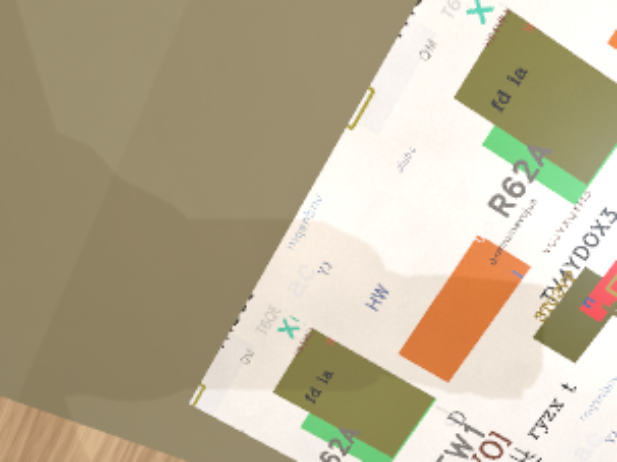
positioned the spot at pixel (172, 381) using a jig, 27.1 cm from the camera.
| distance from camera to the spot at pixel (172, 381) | 27.1 cm |
